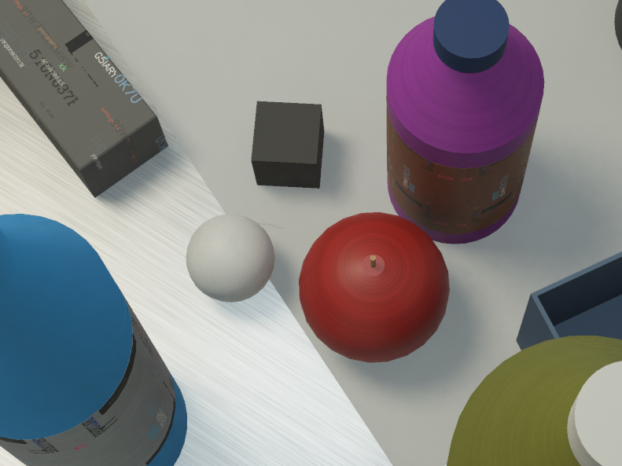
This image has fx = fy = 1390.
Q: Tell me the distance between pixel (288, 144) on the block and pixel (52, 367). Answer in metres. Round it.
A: roughly 0.24m
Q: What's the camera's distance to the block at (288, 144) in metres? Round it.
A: The block at (288, 144) sits about 0.68m away.
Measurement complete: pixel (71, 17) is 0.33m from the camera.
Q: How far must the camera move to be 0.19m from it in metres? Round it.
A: It works out to 0.14m.
